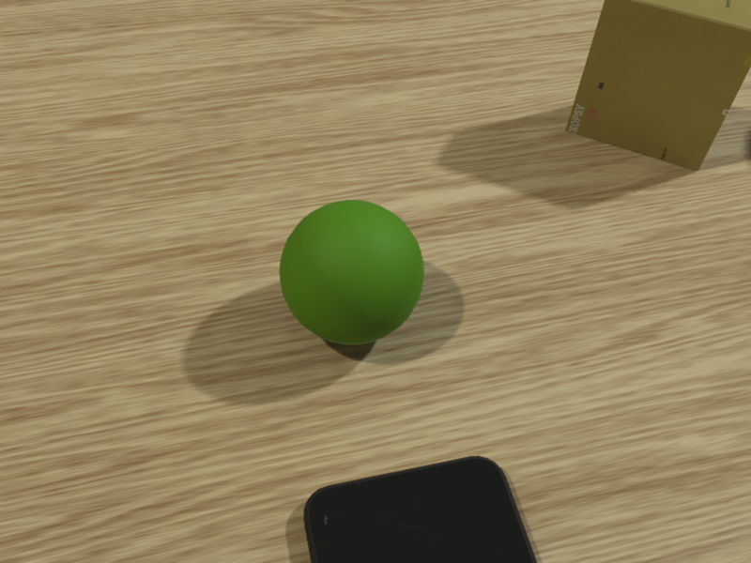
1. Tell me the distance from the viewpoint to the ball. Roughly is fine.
Estimated at 0.27 m.
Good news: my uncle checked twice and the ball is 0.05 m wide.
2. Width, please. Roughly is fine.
0.05 m
